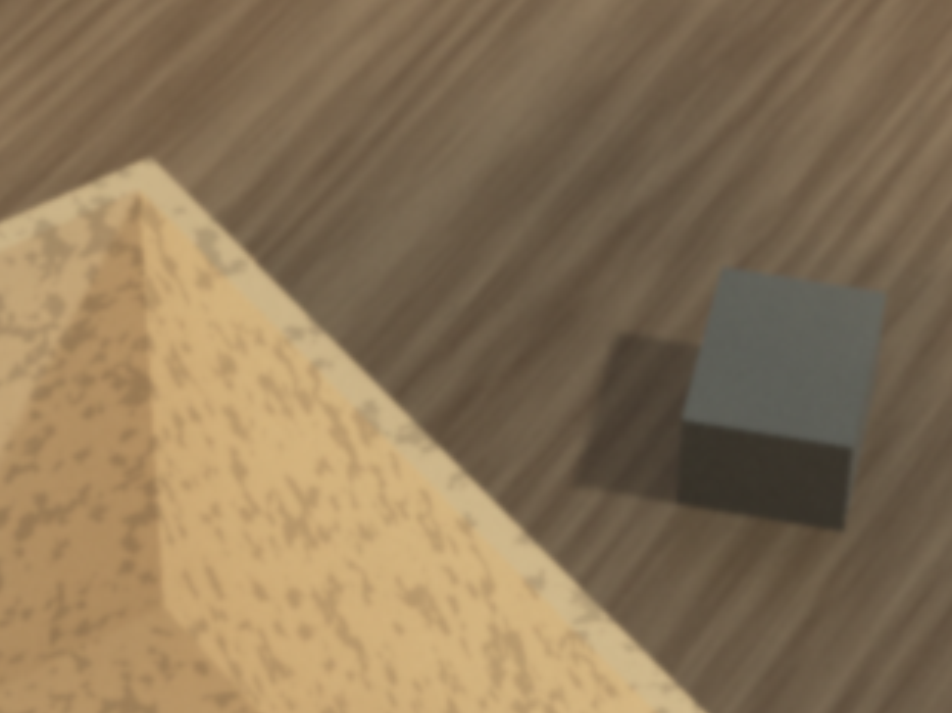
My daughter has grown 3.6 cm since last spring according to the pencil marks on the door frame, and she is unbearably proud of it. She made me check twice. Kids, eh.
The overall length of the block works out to 3.4 cm.
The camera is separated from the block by 53.8 cm.
